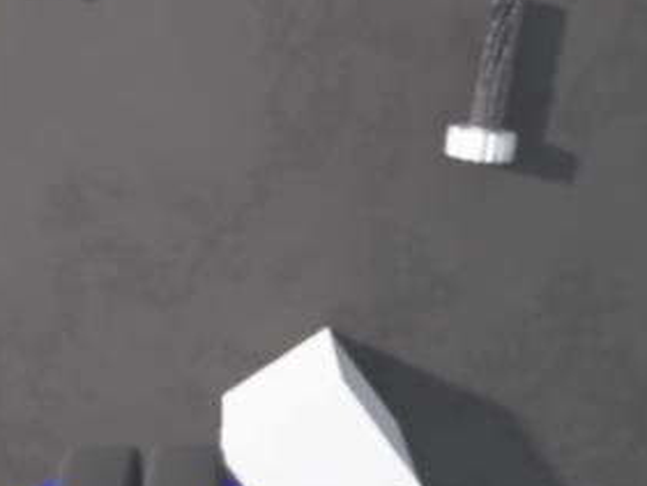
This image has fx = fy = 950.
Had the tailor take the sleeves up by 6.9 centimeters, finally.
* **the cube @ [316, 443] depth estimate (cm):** 20
